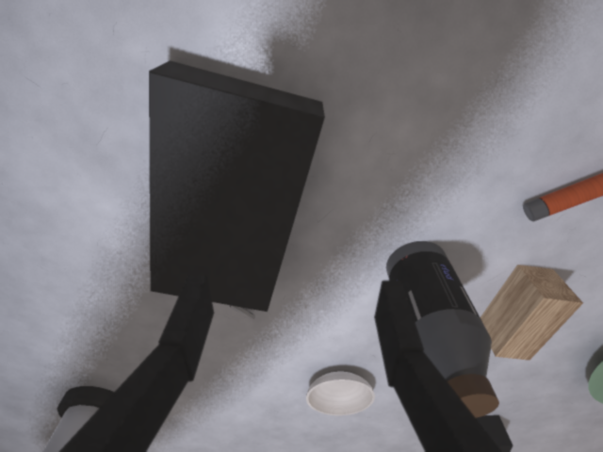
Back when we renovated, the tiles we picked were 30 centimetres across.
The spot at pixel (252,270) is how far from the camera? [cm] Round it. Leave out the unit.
28

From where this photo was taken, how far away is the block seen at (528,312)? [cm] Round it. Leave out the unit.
30

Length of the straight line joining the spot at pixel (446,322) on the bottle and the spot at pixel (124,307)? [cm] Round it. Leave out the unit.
32

